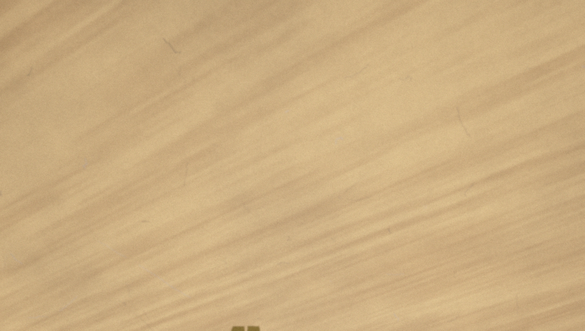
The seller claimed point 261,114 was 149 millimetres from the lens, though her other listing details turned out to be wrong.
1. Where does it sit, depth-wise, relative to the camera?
128 millimetres.
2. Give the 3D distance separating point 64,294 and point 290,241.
94 millimetres.
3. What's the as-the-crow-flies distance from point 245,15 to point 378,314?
128 millimetres.
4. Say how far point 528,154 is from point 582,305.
83 millimetres.
